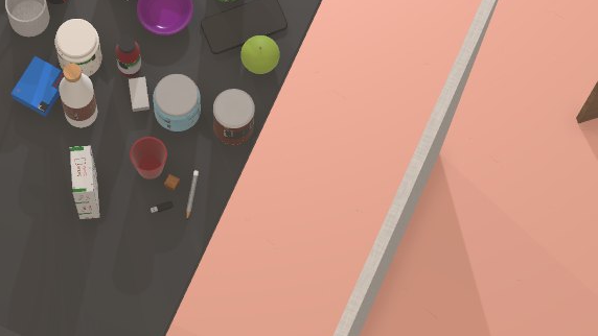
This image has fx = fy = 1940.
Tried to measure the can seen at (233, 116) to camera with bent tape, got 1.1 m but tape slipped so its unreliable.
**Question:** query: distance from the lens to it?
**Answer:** 3.45 m.

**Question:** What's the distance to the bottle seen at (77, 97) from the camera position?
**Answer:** Estimated at 3.41 m.

